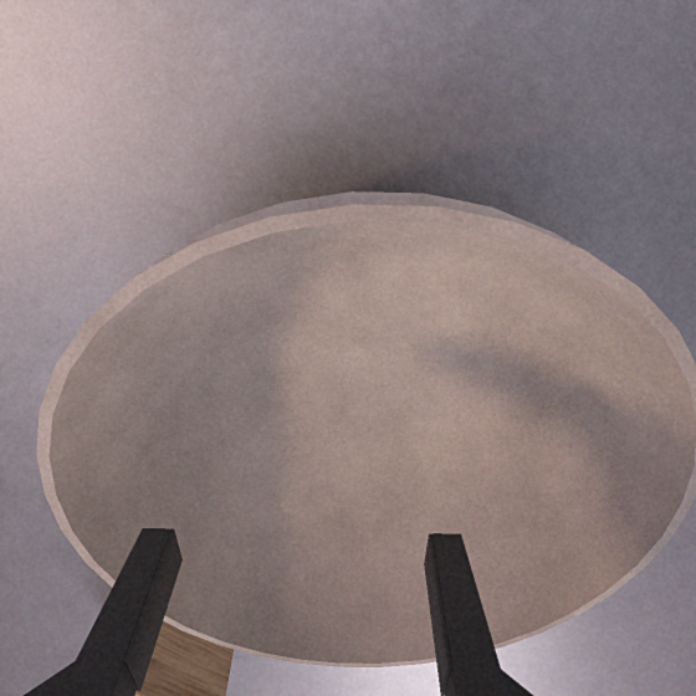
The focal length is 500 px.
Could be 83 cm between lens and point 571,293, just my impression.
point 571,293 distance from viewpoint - 13.8 cm.
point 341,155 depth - 15.5 cm.
